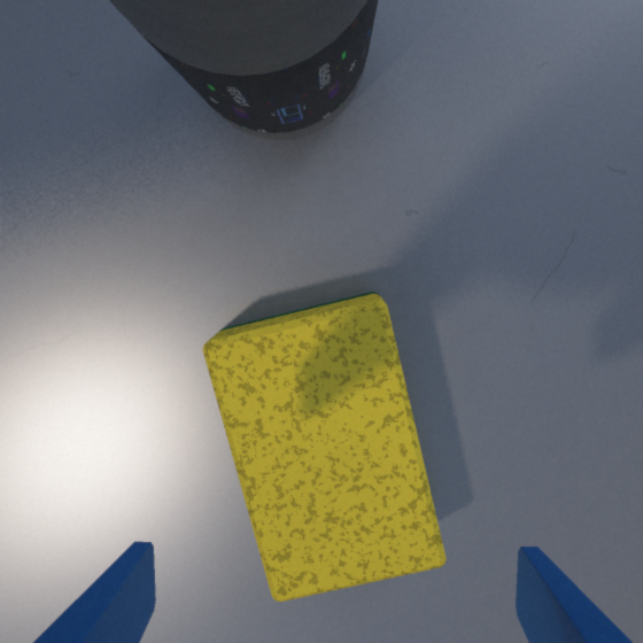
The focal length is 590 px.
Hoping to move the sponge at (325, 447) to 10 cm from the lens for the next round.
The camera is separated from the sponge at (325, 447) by 18 cm.
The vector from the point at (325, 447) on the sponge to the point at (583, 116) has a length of 13 cm.
